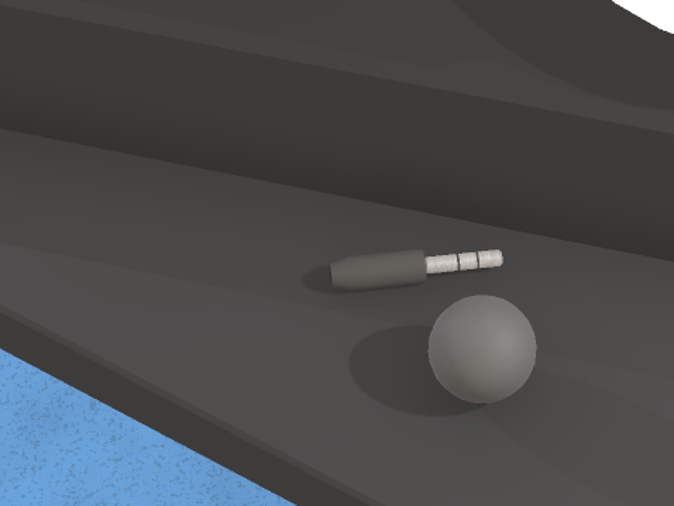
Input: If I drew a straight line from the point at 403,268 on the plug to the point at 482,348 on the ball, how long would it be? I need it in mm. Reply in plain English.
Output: Close to 66 mm.
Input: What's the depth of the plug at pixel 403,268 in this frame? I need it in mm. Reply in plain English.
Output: Roughly 1185 mm.
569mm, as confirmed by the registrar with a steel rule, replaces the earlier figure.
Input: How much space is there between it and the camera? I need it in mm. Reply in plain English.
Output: That's given as 569 mm.
